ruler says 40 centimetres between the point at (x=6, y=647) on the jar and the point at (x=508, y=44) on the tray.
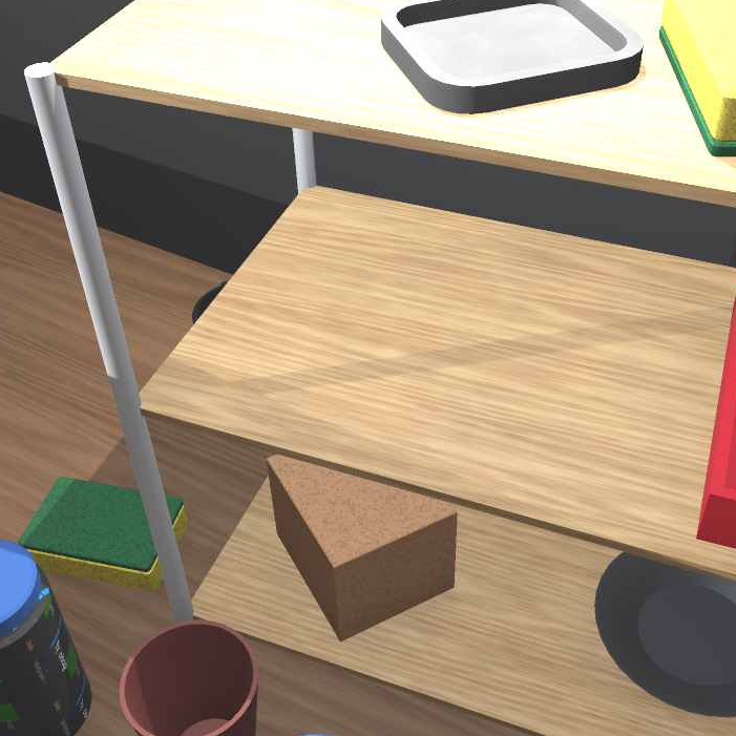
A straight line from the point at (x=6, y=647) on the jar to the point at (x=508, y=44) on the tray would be 40 centimetres long.
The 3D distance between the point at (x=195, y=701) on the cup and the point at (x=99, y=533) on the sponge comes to 15.1 centimetres.
